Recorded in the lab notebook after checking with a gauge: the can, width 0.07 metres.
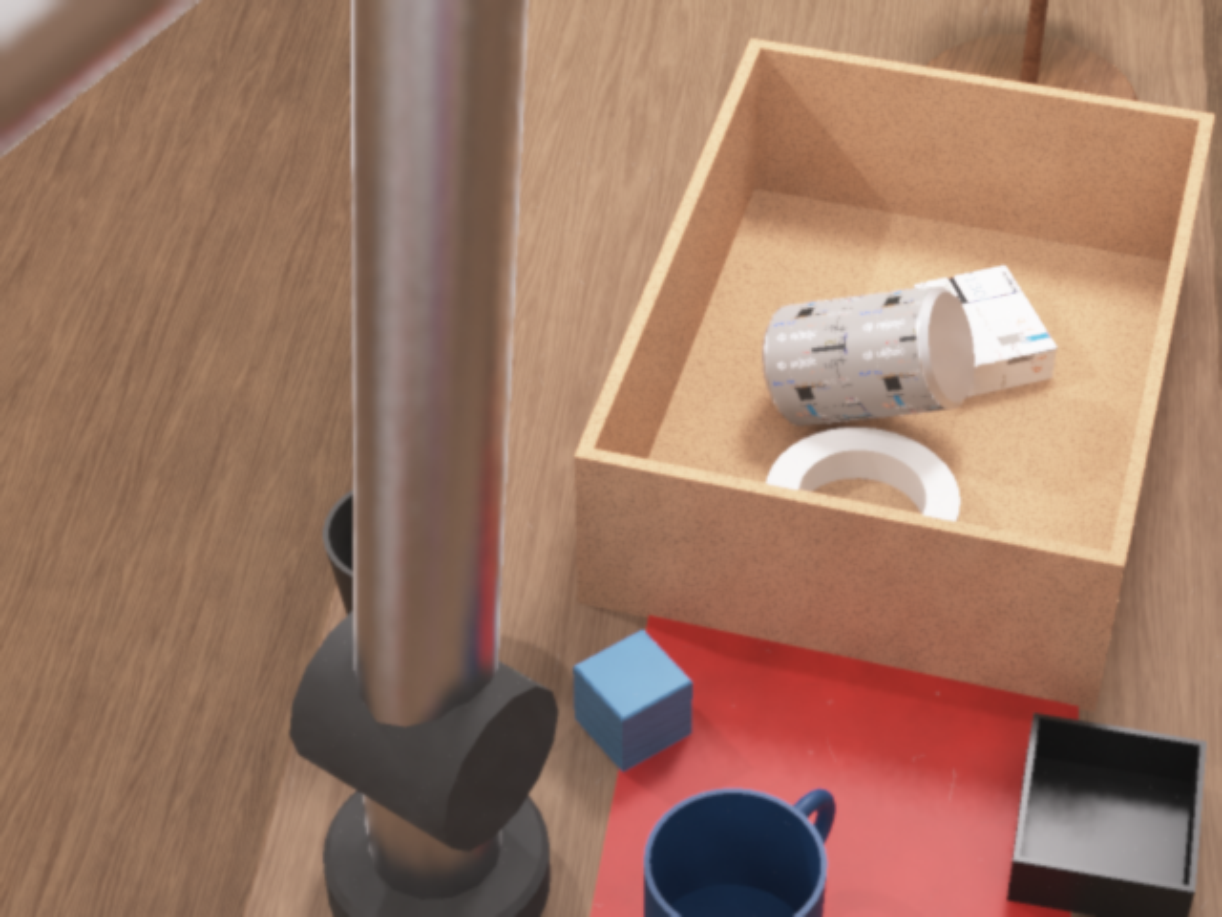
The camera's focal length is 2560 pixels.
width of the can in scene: 0.07 metres
